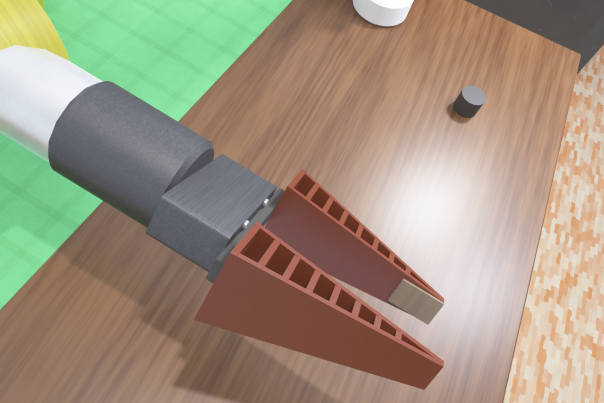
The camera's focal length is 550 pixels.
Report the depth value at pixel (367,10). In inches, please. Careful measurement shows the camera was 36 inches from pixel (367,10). 36 inches
